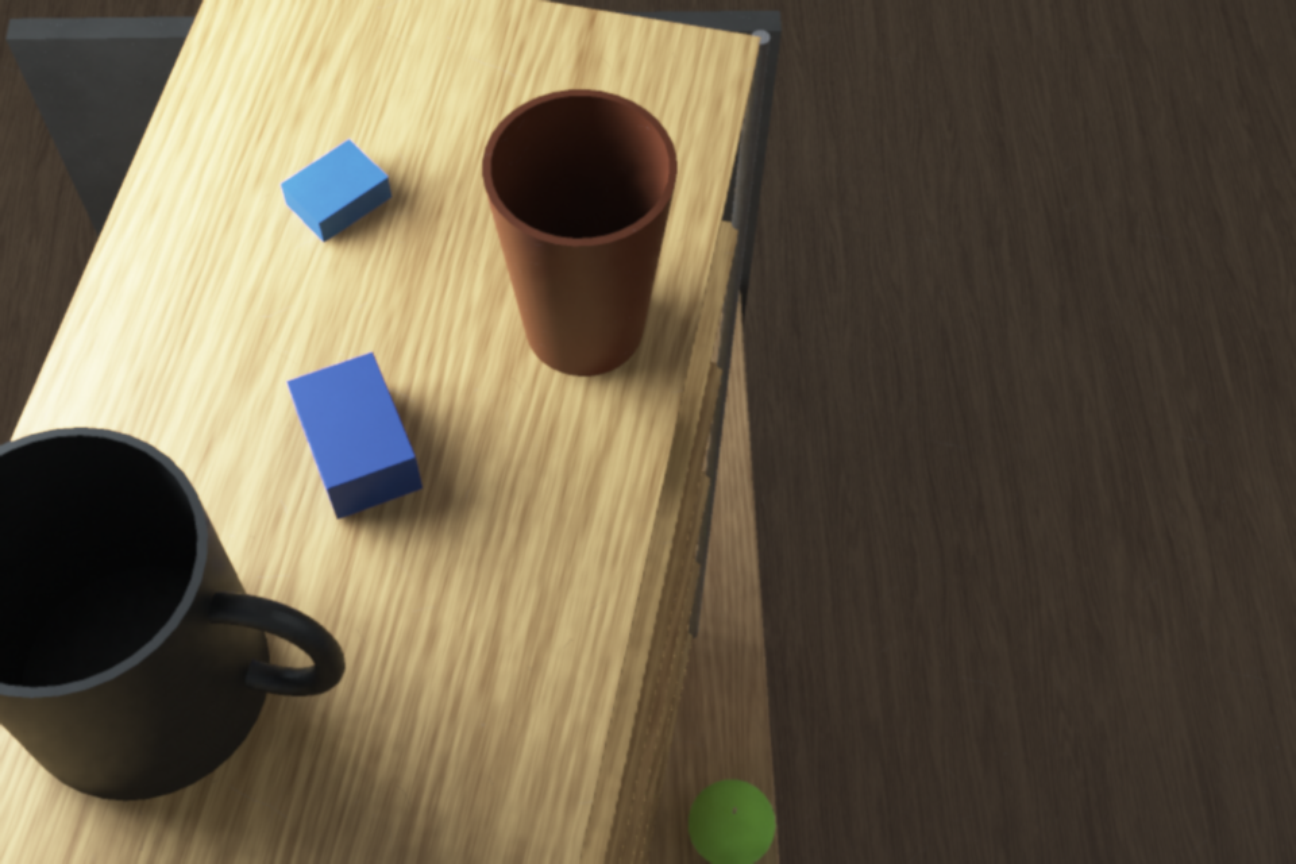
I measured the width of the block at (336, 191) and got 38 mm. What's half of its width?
Going by the figure you gave, it's 19 mm.
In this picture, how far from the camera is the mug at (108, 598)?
That's 602 mm.
